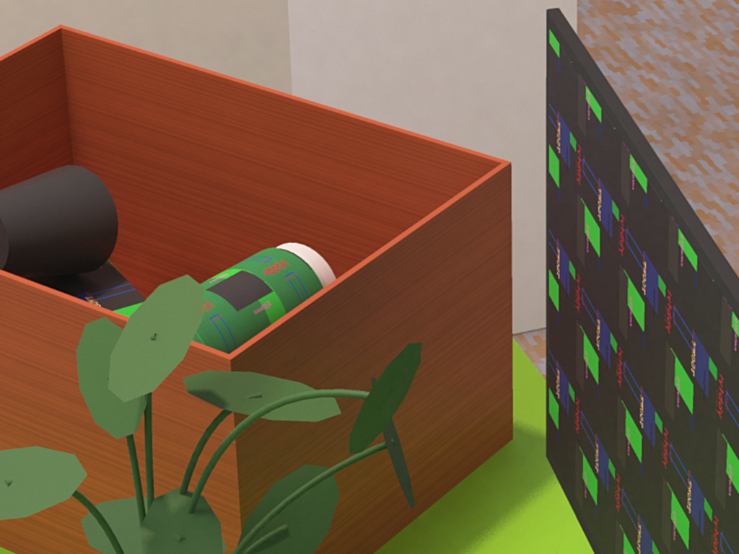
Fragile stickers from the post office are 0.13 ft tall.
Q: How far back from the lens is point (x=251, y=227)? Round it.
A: around 7 ft
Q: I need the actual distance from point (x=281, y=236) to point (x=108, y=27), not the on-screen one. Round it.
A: around 2 ft
